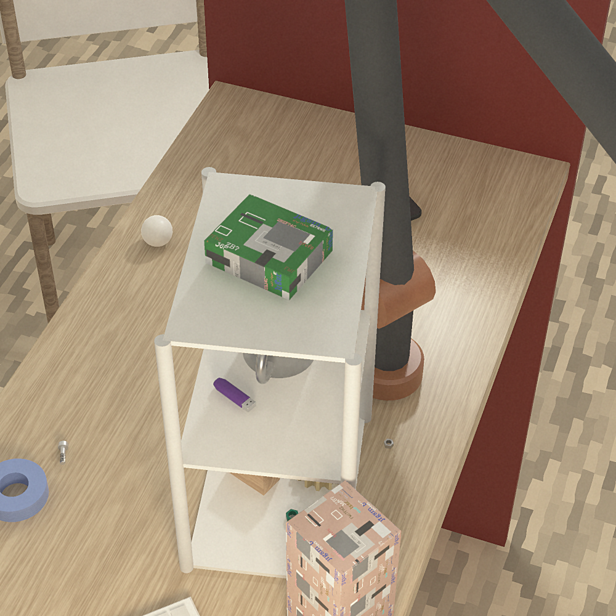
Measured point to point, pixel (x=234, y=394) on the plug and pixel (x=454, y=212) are 22.4 inches apart.
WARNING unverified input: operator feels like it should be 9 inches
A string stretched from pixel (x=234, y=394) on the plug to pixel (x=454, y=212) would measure 22.4 inches.
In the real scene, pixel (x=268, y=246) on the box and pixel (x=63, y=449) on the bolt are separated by 17.3 inches, point to point.
